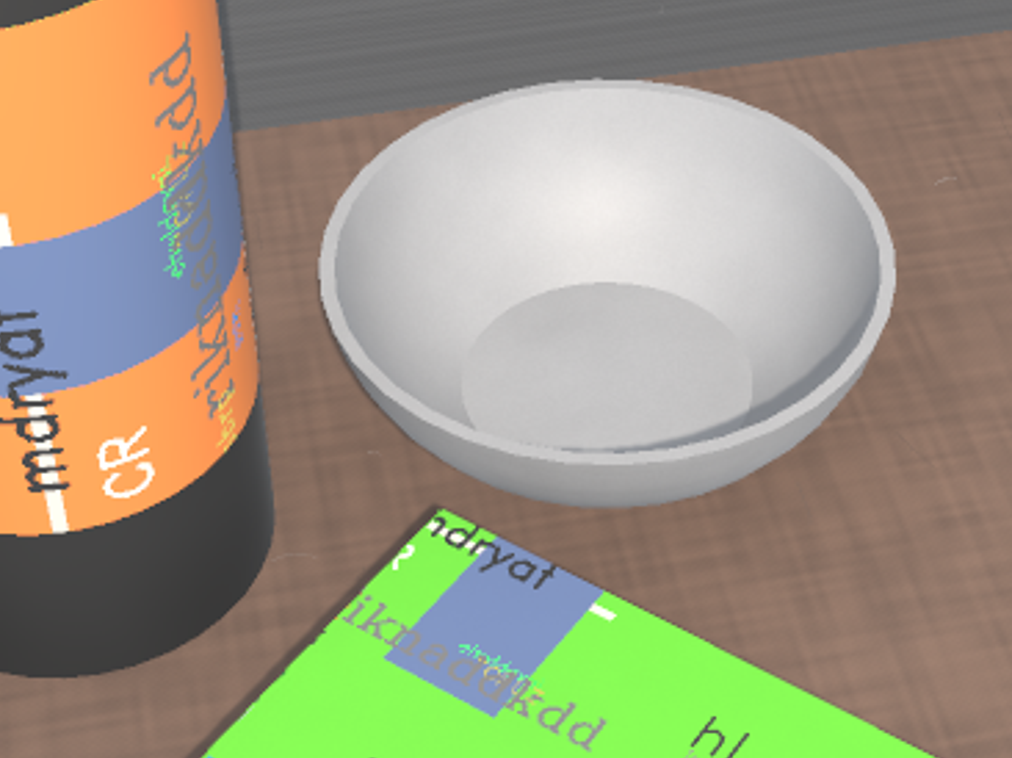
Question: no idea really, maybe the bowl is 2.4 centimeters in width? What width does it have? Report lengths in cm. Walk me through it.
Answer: Depth ≈ 51.8 cm
Opposite edges: (322, 294), (891, 294)
Size in pixels = 891 − 322 = 569 px
Focal length ≈ 2630 px
Real size = depth × size in pixels ÷ focal length = 51.8 × 569 ÷ 2630 = 11.2 cm
